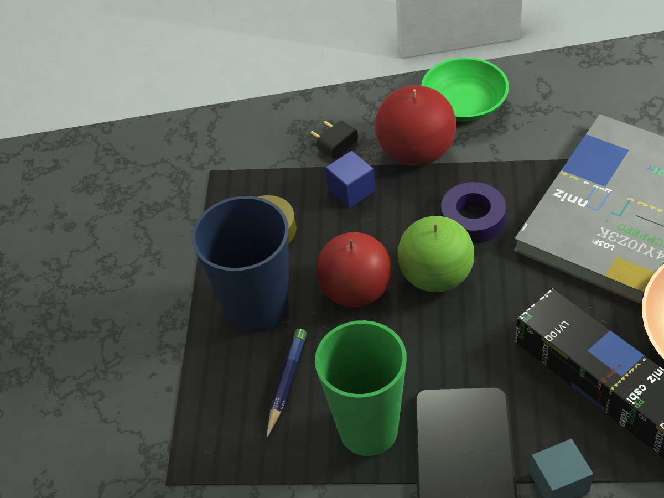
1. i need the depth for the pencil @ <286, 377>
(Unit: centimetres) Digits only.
93.3
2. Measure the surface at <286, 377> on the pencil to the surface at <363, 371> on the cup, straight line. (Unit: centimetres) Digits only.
8.1
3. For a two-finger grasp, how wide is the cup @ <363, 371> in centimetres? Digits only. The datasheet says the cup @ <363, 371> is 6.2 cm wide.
6.2
